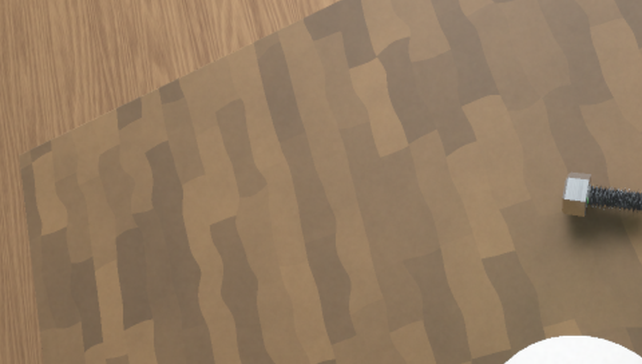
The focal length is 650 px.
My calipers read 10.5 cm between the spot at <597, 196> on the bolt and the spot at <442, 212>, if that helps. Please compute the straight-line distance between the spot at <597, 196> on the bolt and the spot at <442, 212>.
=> 10.5 cm
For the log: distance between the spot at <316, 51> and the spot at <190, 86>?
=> 11.8 cm
